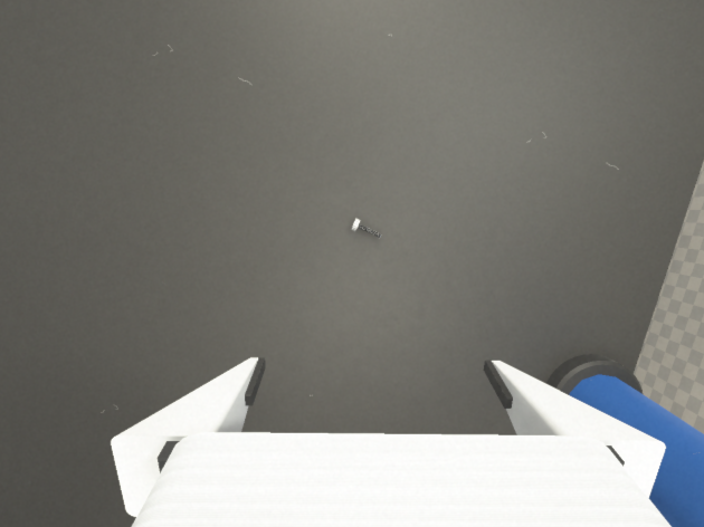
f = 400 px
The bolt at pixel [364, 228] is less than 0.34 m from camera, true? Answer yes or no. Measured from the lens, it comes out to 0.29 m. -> Yes.
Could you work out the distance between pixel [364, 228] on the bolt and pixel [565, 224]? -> About 0.15 m.
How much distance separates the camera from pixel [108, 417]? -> About 0.31 m.
